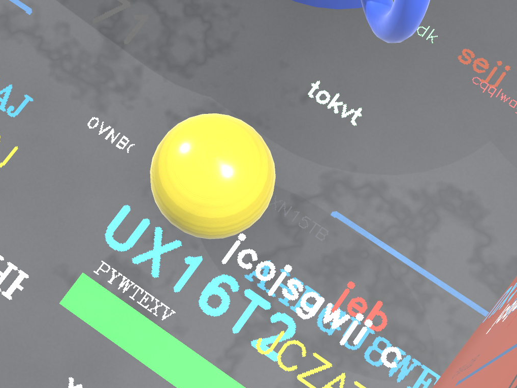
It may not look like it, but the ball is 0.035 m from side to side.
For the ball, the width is 0.035 m.
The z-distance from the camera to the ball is 0.299 m.
